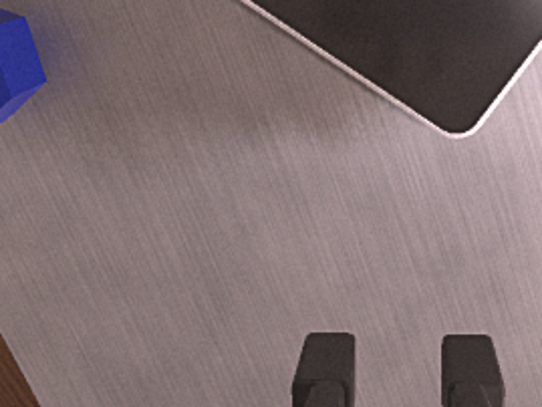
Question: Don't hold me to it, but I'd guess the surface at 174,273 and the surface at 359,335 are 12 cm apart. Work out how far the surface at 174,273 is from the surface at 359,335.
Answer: About 7.2 cm.

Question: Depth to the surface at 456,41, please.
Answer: About 19.3 cm.

